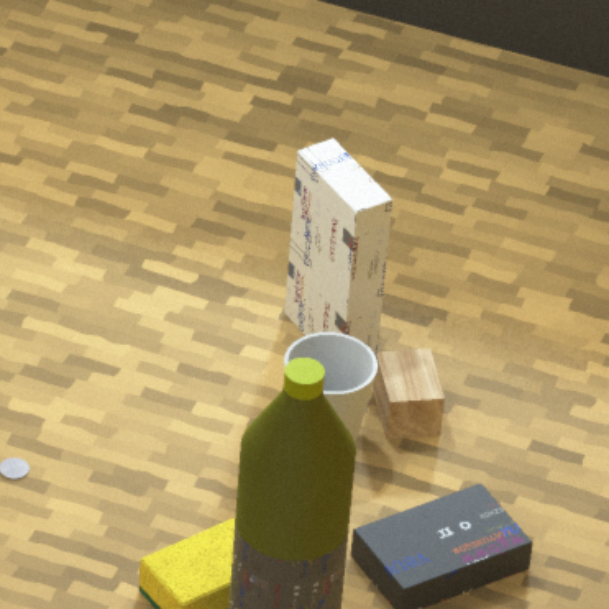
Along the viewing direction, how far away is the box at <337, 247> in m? approx. 3.68 m
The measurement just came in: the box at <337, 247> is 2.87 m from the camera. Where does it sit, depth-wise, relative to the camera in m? 2.87 m
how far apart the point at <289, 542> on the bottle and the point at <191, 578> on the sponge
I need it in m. approx. 0.14 m
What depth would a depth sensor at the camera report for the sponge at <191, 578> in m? approx. 2.74 m
